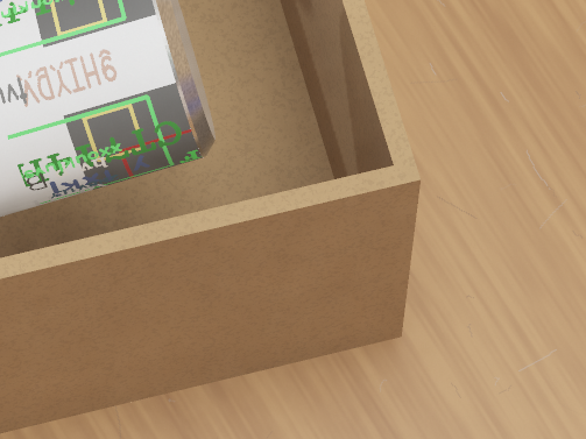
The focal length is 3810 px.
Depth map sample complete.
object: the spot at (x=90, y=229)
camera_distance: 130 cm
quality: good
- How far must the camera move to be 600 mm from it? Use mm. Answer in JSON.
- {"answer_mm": 700}
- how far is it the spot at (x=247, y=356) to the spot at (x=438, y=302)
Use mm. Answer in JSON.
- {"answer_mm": 72}
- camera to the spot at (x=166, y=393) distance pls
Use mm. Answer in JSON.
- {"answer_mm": 1278}
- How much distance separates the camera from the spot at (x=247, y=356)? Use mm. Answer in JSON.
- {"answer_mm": 1269}
